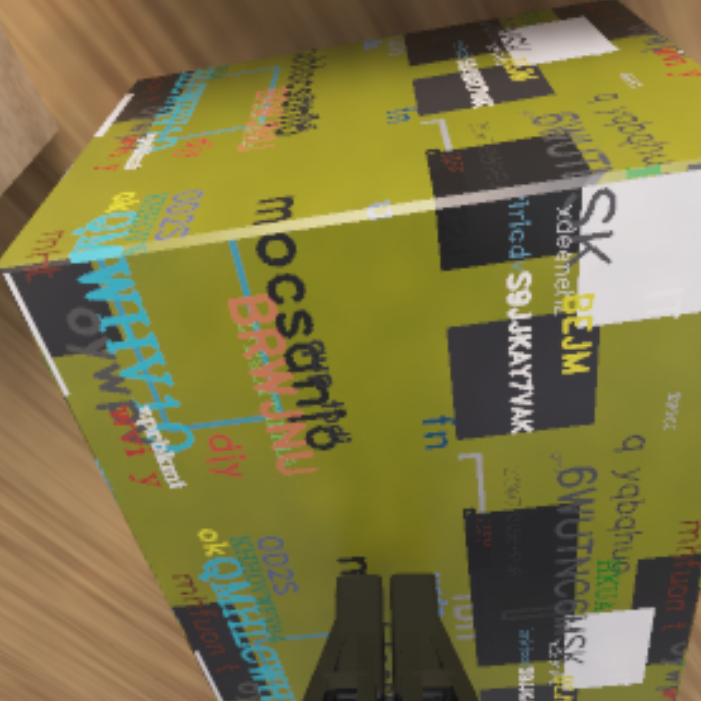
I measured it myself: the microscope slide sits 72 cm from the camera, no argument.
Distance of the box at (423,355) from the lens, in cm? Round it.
9 cm
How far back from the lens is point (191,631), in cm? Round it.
12 cm
